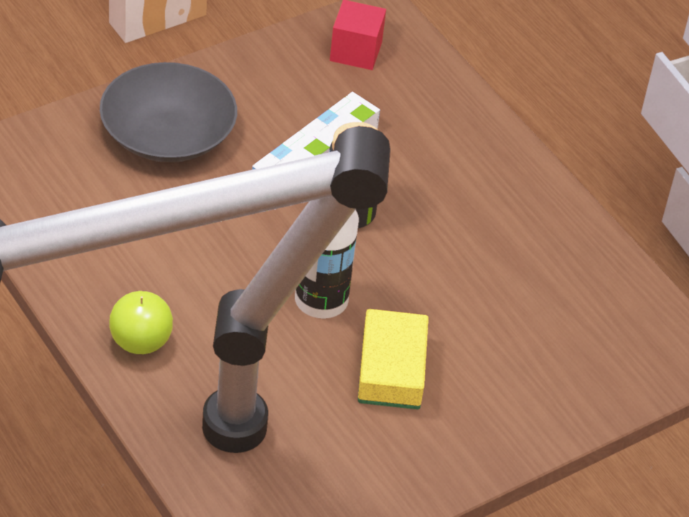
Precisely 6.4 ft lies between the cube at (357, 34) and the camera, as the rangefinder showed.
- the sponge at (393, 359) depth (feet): 5.6
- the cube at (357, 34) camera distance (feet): 6.4
